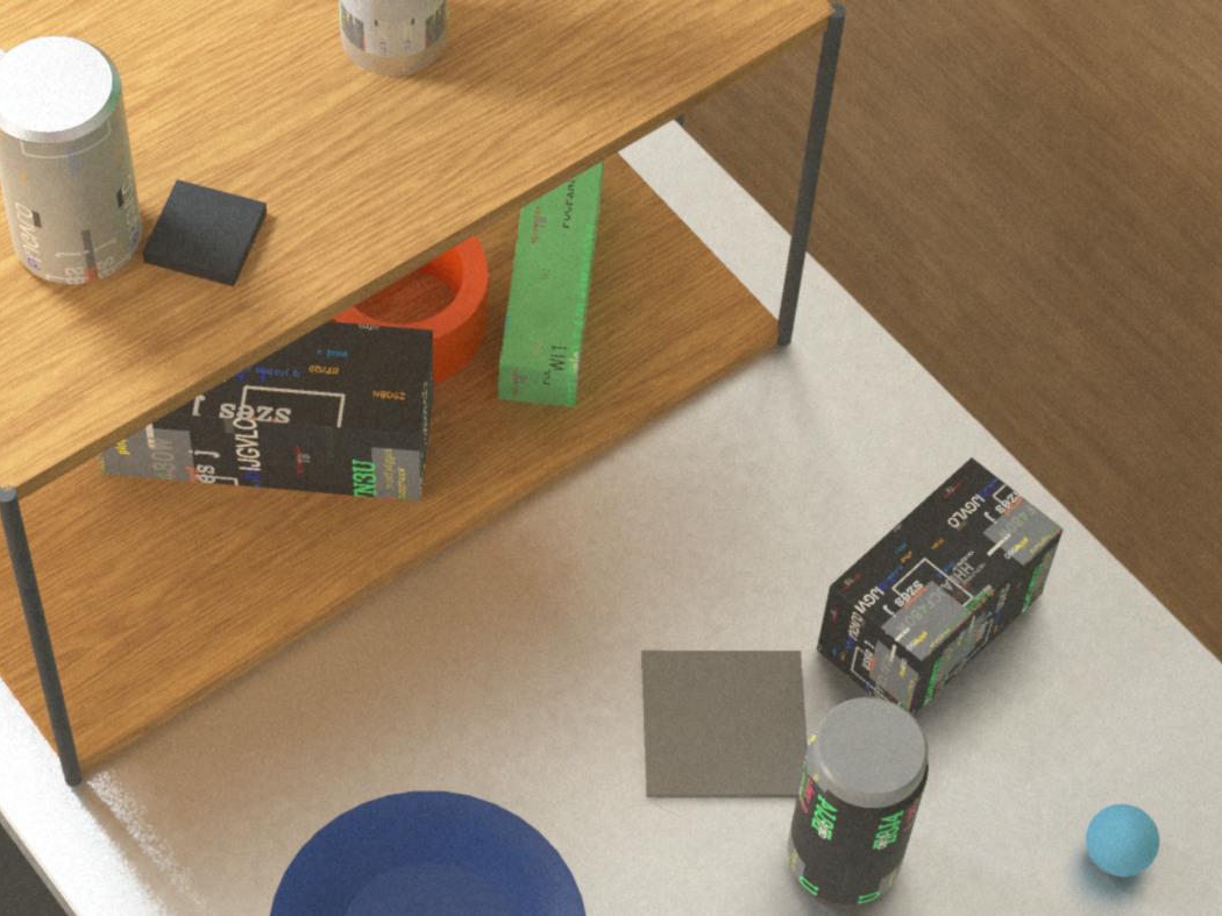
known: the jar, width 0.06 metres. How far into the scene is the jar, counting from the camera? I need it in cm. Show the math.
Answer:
Actual size = 6.0 cm (from the question)
Endpoints: (799, 786), (916, 815)
Size in the image = sqrt((916 - 799)^2 + (815 - 786)^2) = 121 px
Focal length: about 3010 px
Depth = focal length * actual size / size in the image = 3010 * 6.0 / 121 = 149.3 cm
